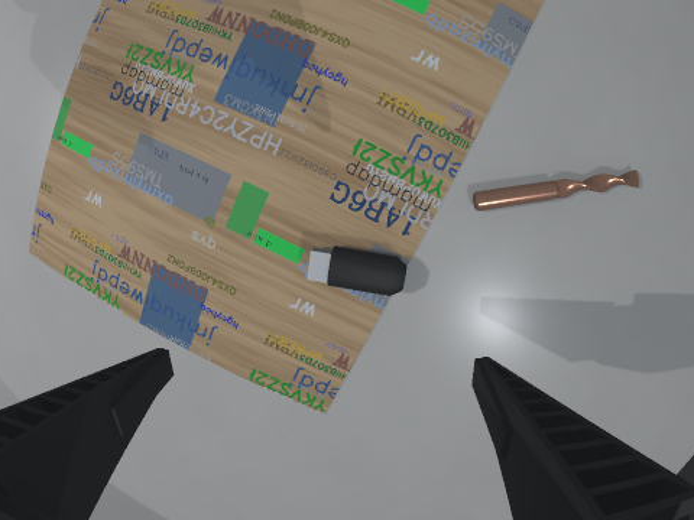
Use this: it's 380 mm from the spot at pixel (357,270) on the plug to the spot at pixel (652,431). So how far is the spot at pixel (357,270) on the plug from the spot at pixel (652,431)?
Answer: 380 mm, as you mentioned.
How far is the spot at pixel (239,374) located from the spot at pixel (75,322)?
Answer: It comes to 180 mm.
